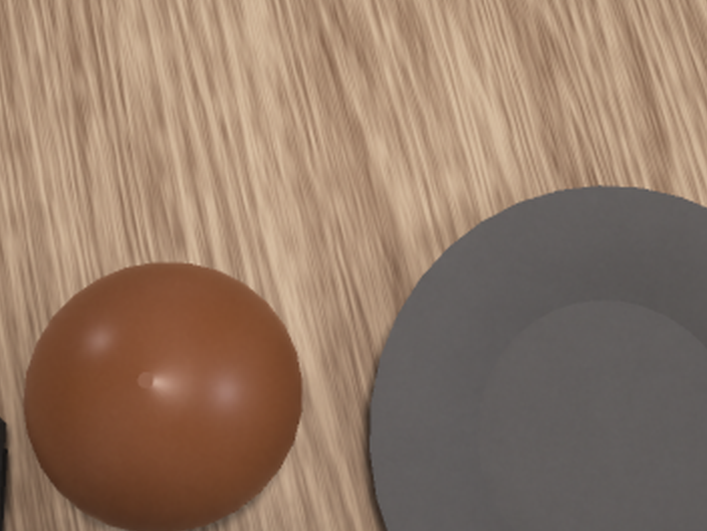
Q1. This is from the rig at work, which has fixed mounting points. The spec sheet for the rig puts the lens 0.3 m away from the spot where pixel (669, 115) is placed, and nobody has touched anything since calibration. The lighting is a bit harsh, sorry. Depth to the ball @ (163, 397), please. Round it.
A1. 0.21 m

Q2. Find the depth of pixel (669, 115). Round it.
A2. 0.3 m

